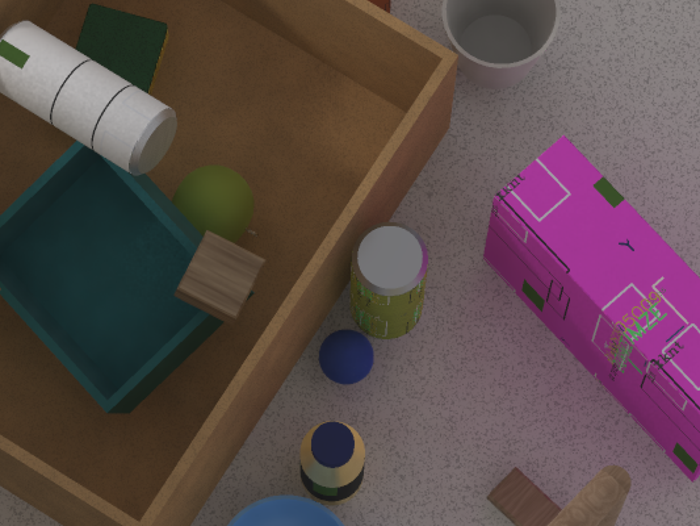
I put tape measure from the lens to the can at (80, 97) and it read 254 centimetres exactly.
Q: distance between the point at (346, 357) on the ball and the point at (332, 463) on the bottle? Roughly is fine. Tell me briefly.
Straight line: 11 centimetres.
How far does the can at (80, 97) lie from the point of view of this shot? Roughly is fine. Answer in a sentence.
I'll go with the given 254 centimetres.
